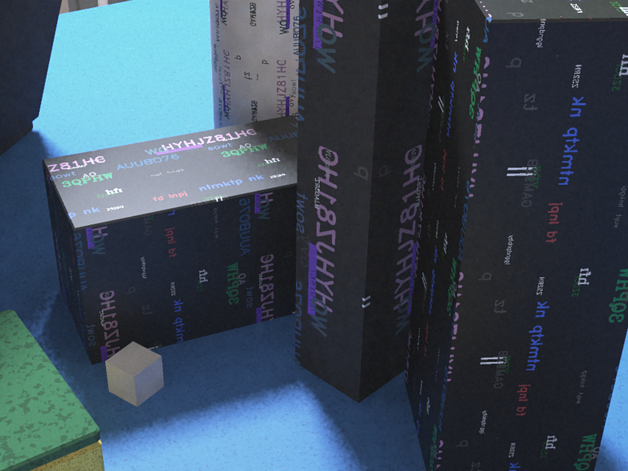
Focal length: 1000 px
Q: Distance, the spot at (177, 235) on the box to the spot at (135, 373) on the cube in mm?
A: Around 63 mm.
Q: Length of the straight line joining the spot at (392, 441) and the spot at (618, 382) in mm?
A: The distance is about 114 mm.
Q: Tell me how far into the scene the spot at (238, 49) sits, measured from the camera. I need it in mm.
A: Its depth is about 520 mm.
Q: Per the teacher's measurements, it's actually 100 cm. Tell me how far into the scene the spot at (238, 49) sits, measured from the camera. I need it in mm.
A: No need to estimate: it's 1000 mm.
